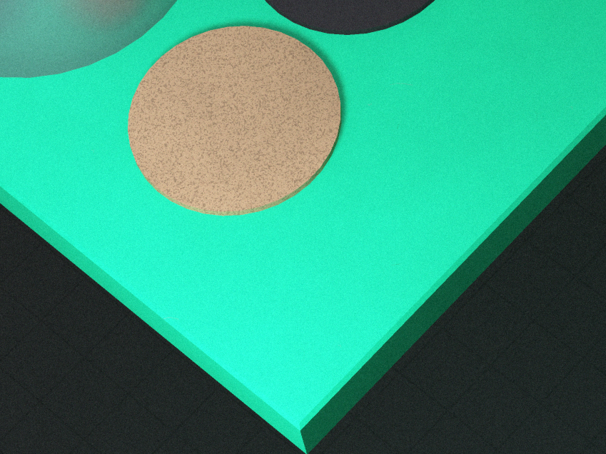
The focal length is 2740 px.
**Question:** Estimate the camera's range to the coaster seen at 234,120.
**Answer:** Close to 127 centimetres.

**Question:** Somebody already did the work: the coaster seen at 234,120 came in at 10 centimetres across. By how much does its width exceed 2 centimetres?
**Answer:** That comes to 8 centimetres.

